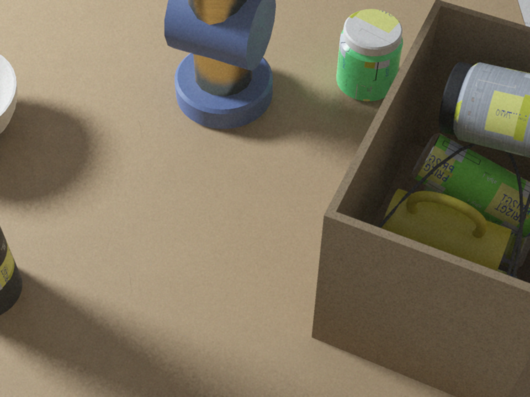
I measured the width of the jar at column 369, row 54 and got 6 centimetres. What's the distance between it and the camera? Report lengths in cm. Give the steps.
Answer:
Actual span = 6.0 cm (from the question)
Endpoints: (339, 52), (399, 58)
Span in the image = sqrt((399 - 339)**2 + (58 - 52)**2) = 60 px
Focal length ~ 880 px
Distance from the camera = focal length * actual span / span in the image = 880 * 6.0 / 60 = 88.0 cm
